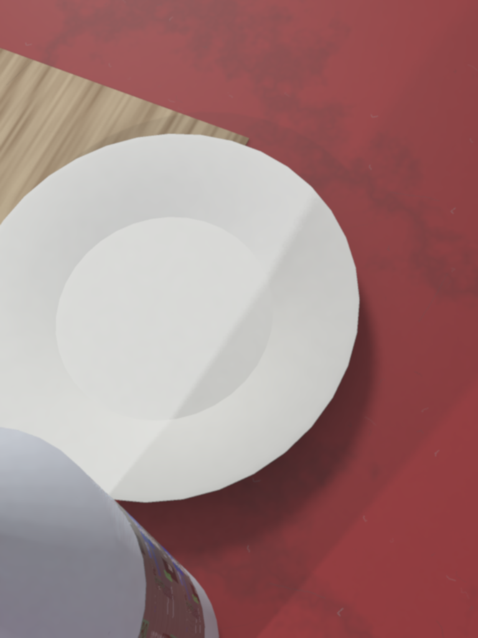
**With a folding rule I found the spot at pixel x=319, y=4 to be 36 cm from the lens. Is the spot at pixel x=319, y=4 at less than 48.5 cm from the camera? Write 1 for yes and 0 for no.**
1

